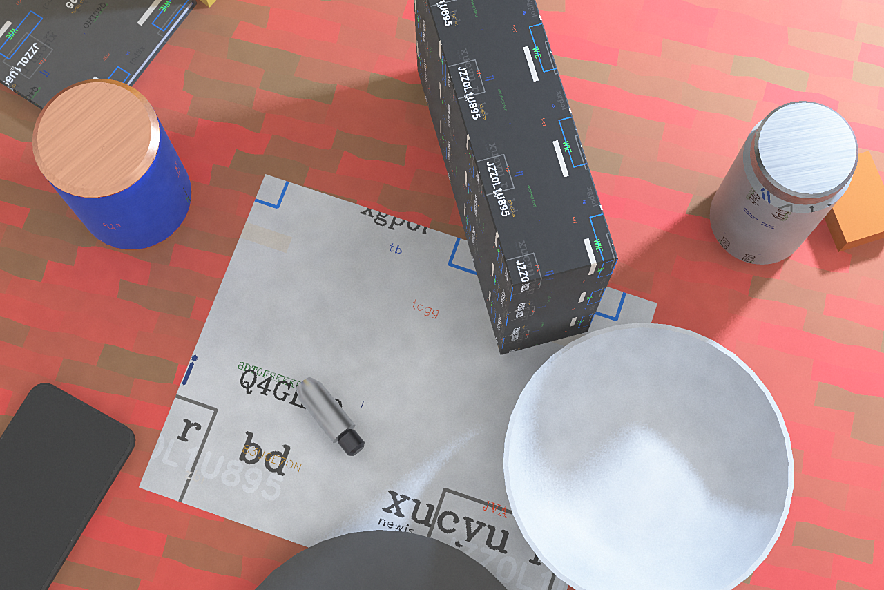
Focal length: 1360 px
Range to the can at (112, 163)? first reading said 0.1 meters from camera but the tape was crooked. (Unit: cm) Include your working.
Real size ~ 7.2 cm
Edges: (65, 202), (162, 126)
Apparent size = sqrt((162 - 65)**2 + (202 - 126)**2) = 123 px
Distance = focal length * real size / apparent size = 1360 * 7.2 / 123 = 79.6 cm
